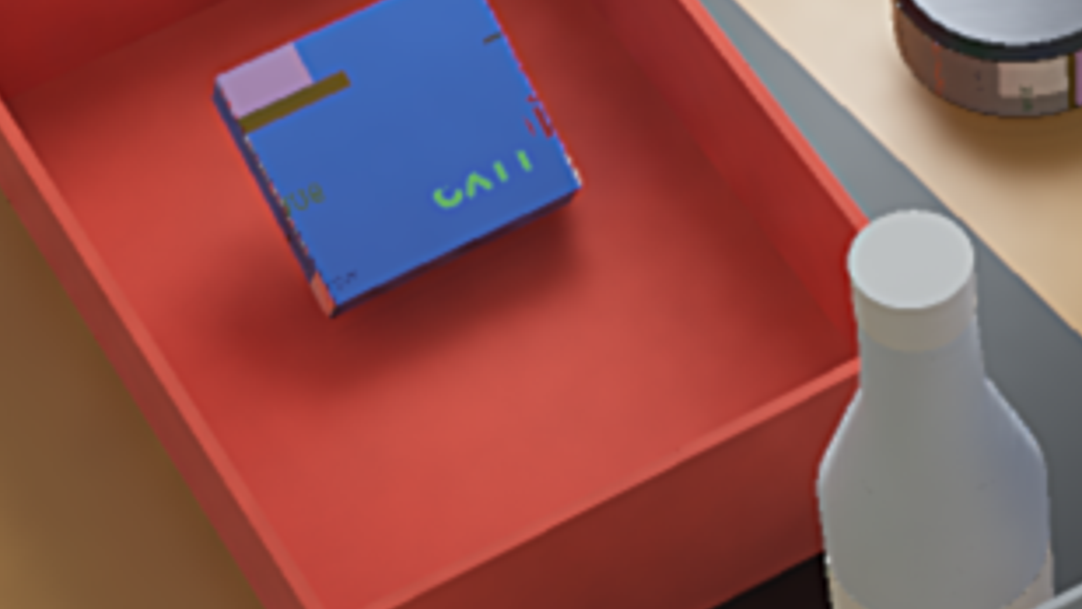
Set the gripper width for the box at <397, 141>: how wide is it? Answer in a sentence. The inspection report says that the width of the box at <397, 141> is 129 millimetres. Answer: No need to estimate: it's 129 millimetres.
